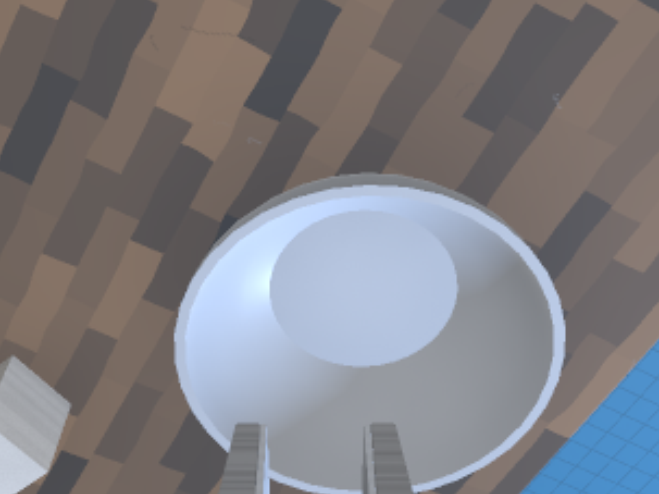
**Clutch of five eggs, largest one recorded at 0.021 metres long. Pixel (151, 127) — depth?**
0.262 metres

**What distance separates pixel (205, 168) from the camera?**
0.269 metres

